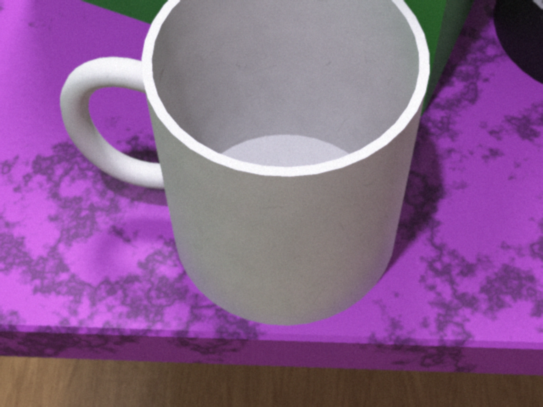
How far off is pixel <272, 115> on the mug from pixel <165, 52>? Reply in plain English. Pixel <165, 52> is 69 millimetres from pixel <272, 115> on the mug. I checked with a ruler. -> The distance from pixel <272, 115> on the mug to pixel <165, 52> is 69 millimetres.
